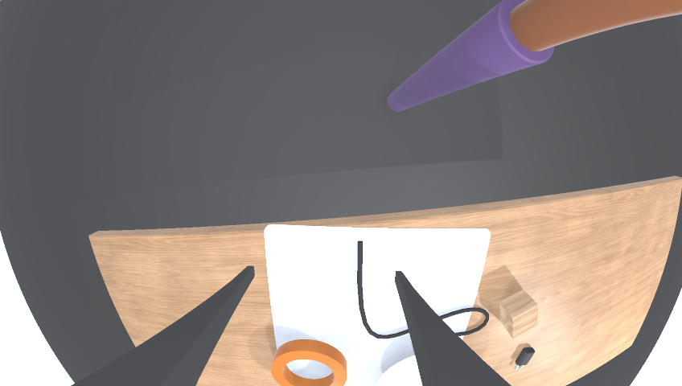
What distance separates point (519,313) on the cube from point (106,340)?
Around 2928 millimetres, point to point.
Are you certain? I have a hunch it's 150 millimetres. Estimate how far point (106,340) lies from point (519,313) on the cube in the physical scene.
Looks like 2928 millimetres.
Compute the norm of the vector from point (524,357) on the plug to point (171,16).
Just about 1837 millimetres.
